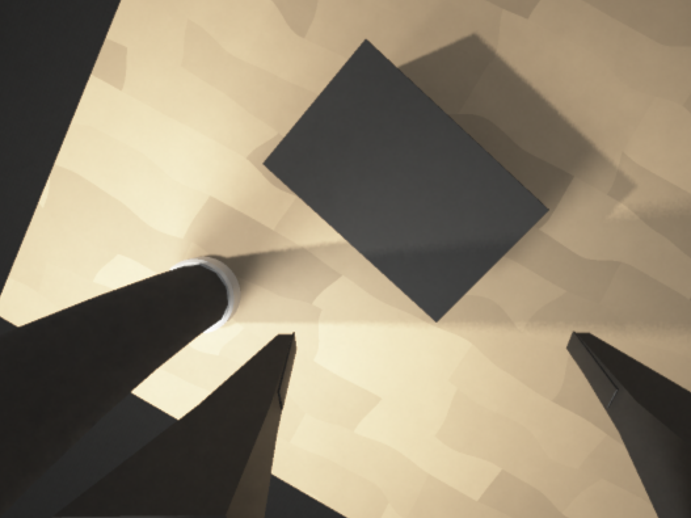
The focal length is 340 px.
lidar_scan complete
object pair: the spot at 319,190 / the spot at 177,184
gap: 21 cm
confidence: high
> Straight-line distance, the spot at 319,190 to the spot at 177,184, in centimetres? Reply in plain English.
21 cm
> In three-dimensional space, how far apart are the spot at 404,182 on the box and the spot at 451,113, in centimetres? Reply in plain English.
13.1 cm
